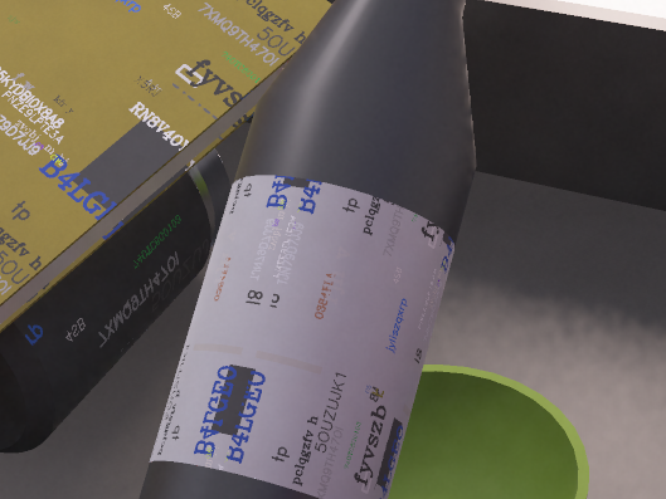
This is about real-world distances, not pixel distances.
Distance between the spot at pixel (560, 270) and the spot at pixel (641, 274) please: ~26 millimetres
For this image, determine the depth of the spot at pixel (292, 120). ~520 millimetres
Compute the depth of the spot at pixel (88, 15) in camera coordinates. ~632 millimetres
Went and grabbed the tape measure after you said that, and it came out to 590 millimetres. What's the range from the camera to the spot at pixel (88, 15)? 590 millimetres
